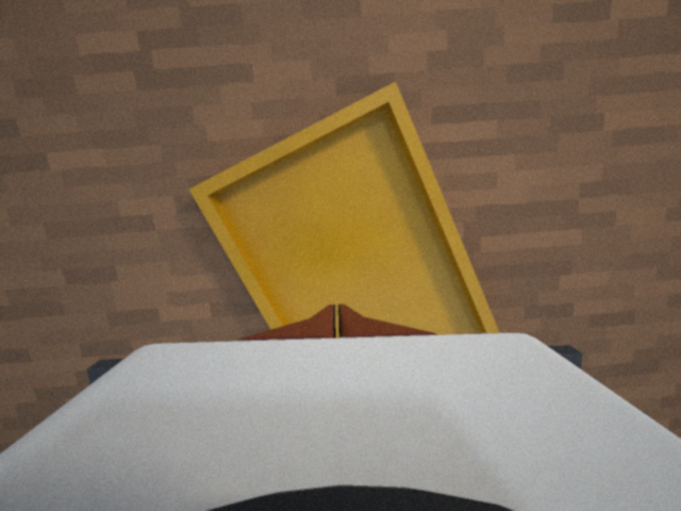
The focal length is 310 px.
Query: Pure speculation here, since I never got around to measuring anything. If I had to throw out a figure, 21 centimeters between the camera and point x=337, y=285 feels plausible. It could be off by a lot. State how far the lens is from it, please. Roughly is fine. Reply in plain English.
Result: Relative to the camera, point x=337, y=285 sits at a depth of 18 centimeters.
